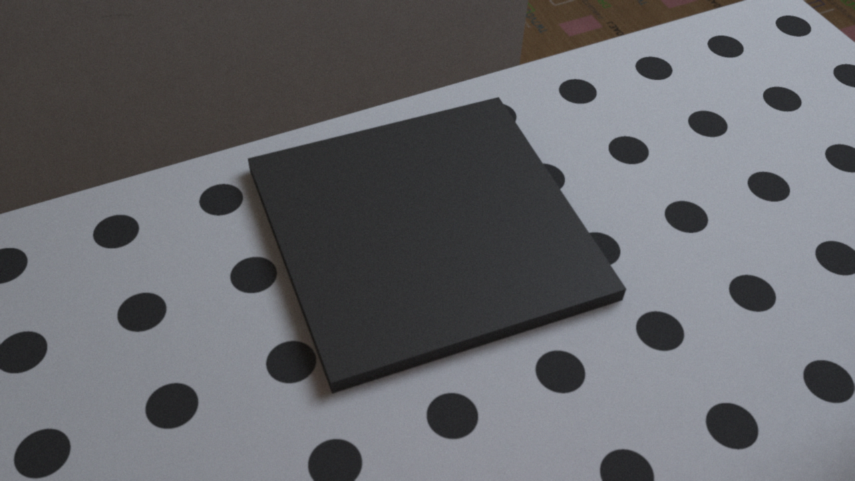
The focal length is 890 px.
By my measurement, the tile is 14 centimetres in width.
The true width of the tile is 14 centimetres.
